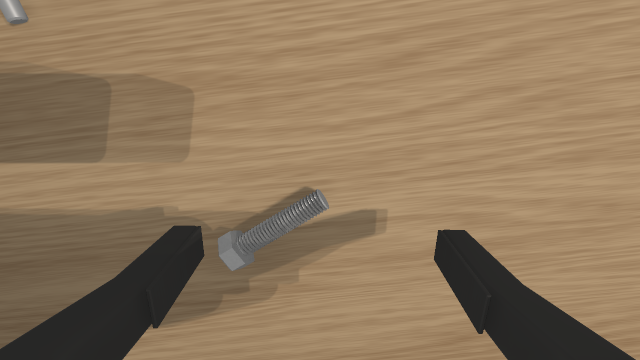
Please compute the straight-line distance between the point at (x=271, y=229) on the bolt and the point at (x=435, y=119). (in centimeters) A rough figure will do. 7 centimetres
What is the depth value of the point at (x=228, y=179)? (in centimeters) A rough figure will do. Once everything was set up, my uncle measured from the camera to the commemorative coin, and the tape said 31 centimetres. 11 centimetres
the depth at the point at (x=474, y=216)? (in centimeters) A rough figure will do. 12 centimetres
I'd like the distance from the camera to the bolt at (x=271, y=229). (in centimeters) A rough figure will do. 11 centimetres
